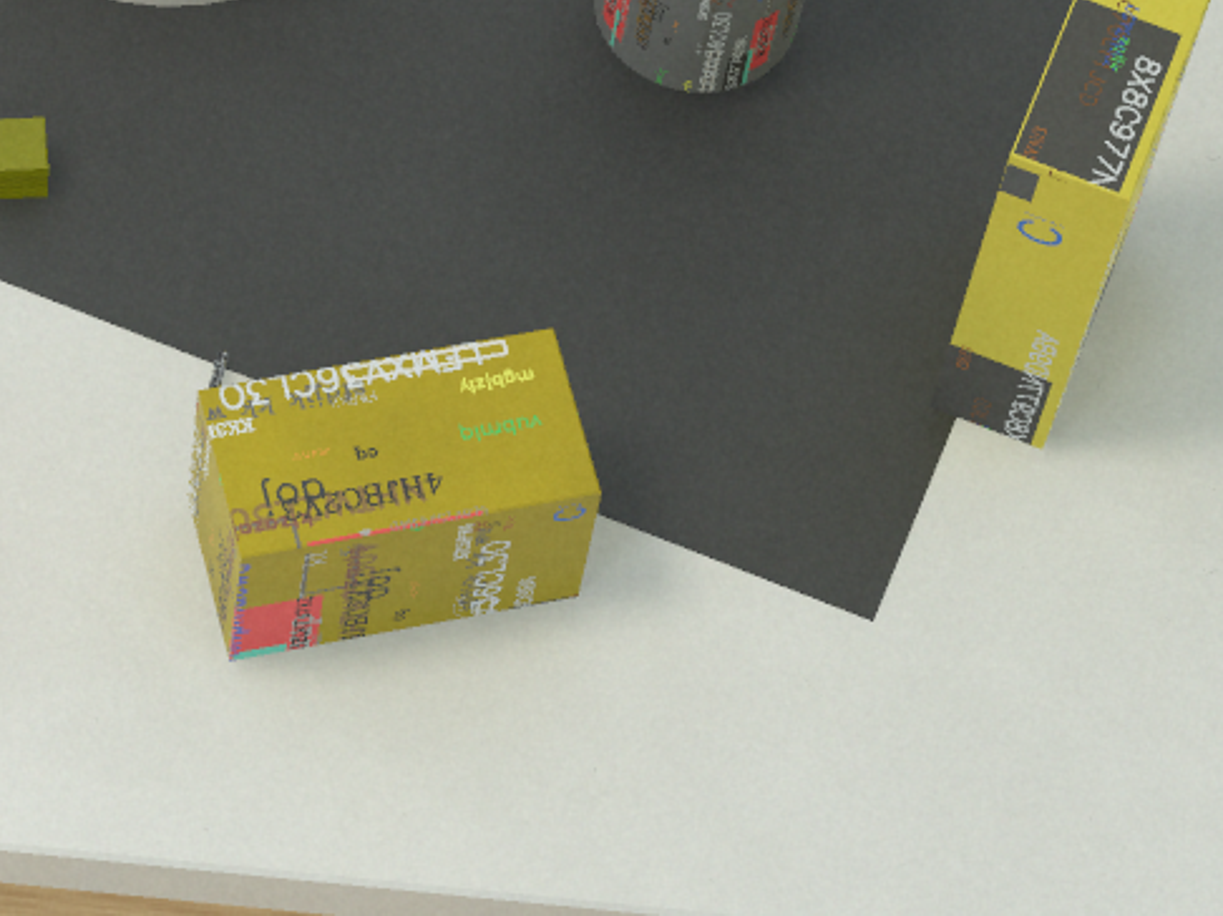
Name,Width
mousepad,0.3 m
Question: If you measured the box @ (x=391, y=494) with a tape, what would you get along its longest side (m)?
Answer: about 0.14 m

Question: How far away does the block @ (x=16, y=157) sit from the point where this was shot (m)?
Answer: about 2.08 m

